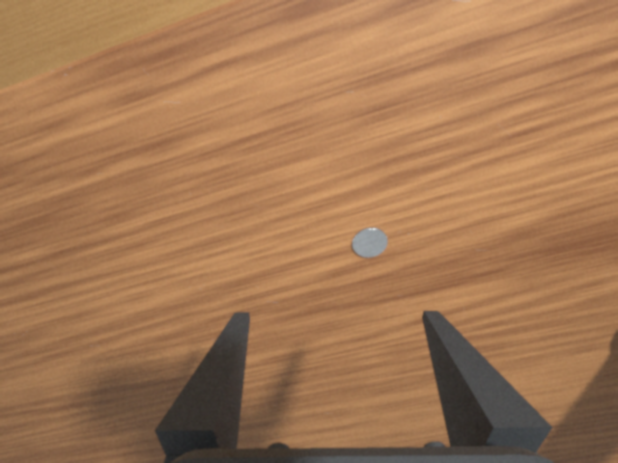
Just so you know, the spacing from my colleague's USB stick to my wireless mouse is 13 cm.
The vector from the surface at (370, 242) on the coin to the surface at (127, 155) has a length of 16.3 cm.
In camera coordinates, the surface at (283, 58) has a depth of 19.6 cm.
